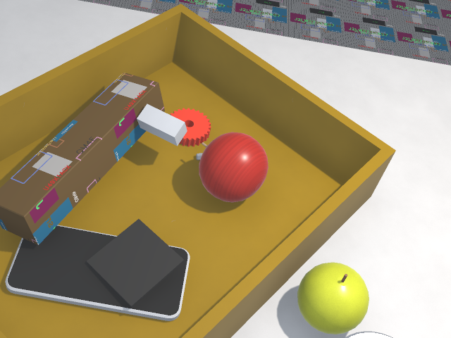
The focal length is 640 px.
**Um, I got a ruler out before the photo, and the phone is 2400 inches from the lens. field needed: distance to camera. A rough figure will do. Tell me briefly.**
It looks closer to 22 inches, so I'd double-check that 2400 inches.

